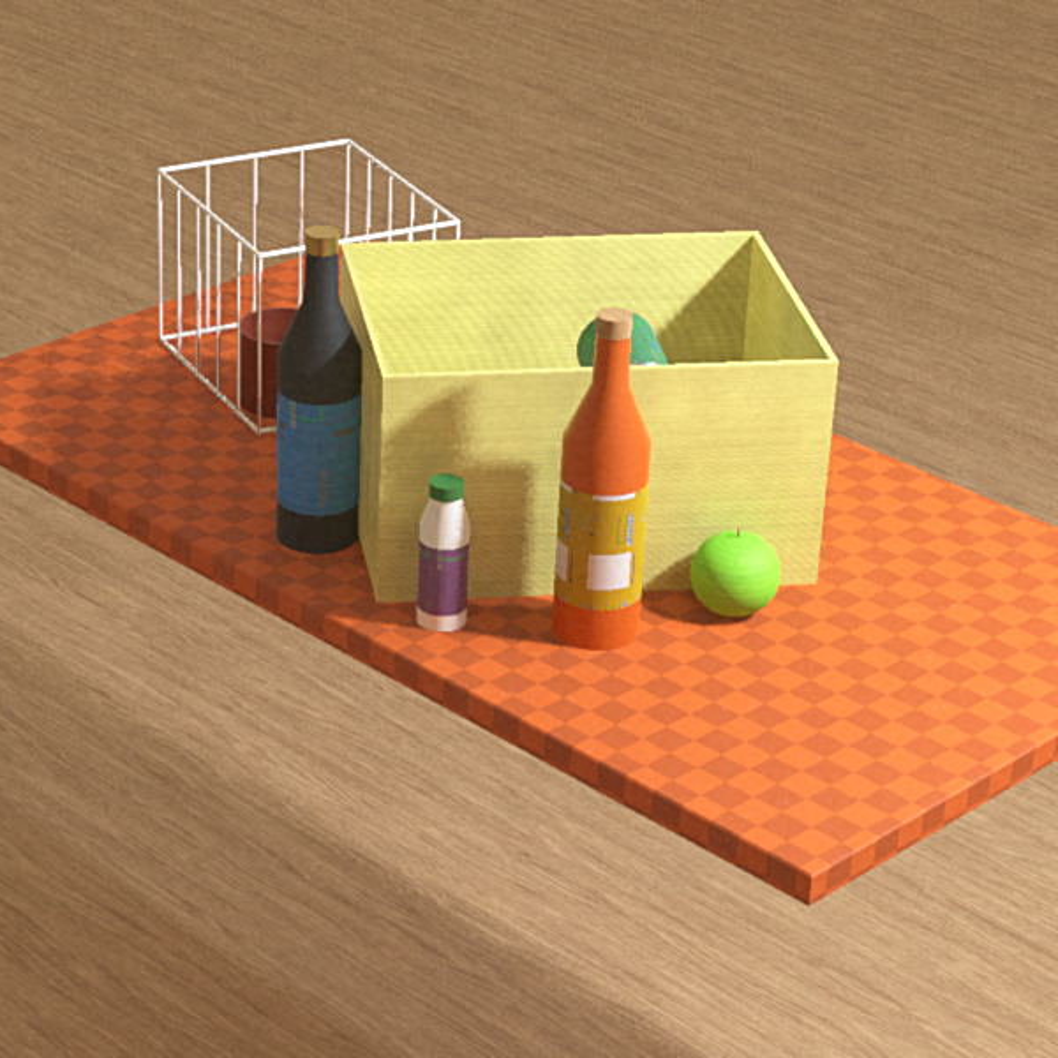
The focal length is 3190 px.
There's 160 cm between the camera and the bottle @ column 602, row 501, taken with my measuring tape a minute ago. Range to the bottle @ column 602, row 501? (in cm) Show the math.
Depth = 160.0 cm, as given
Answer: 160.0 cm
